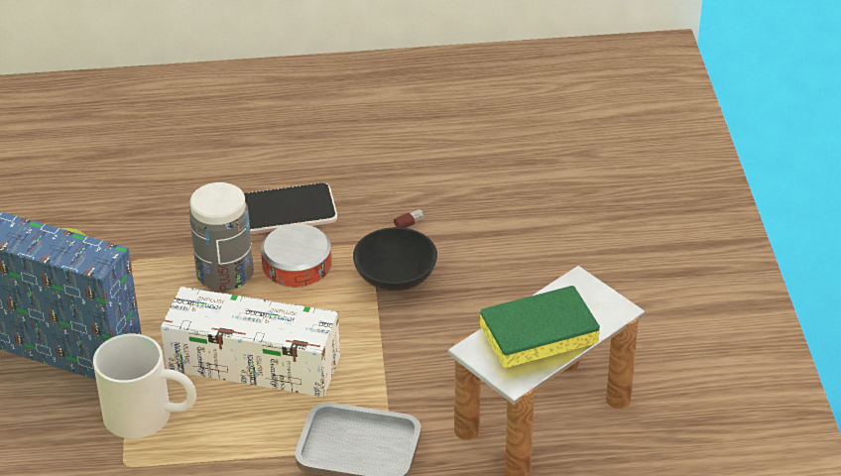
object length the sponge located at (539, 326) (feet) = 0.4
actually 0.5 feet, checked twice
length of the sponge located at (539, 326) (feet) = 0.5
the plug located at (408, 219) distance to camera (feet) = 10.2
